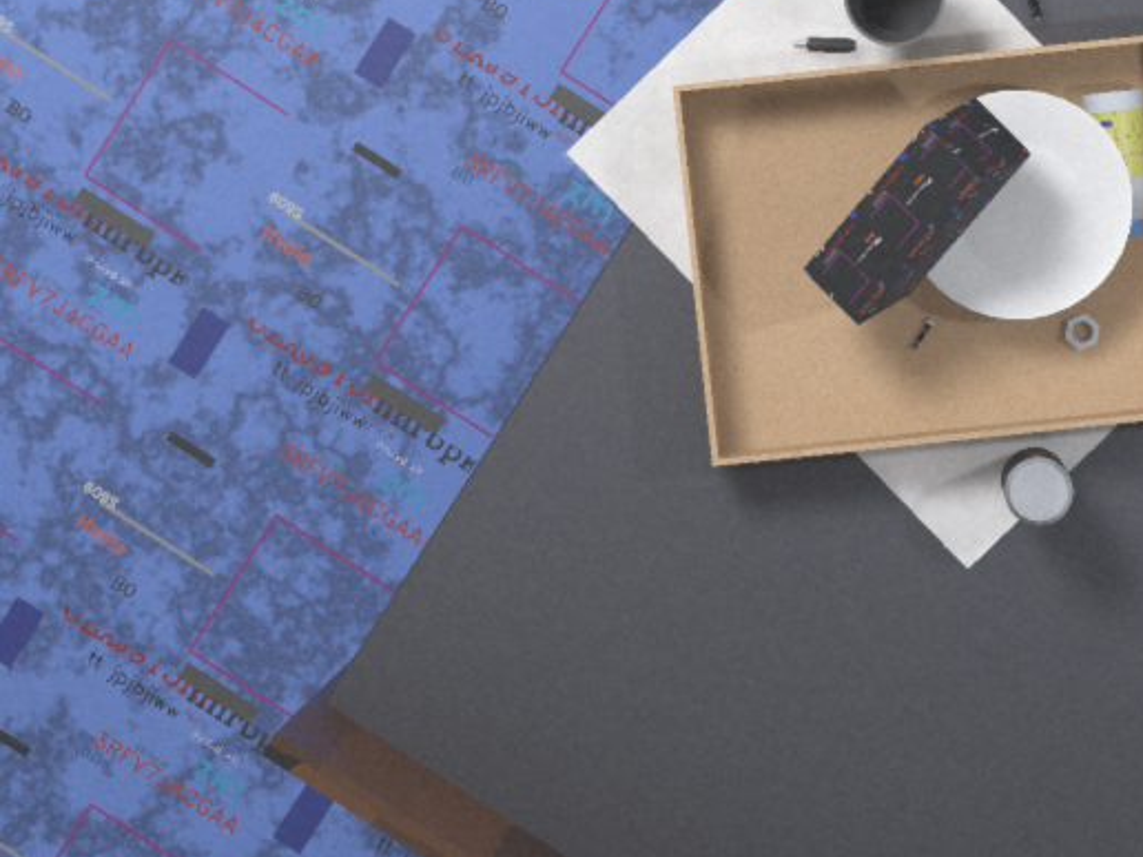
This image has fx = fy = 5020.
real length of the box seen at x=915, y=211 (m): 0.19
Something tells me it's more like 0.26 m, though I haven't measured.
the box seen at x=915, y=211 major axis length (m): 0.19
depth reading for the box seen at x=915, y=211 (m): 3.83
